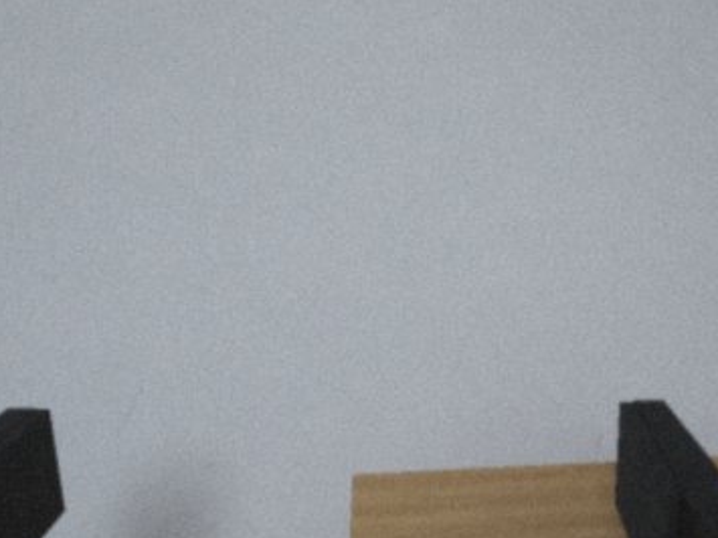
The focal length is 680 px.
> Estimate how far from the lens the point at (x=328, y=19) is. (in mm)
244
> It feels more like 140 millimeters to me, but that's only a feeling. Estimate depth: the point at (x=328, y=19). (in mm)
244
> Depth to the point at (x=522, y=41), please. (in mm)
241
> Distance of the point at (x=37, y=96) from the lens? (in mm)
217
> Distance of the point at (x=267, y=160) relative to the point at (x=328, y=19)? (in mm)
72
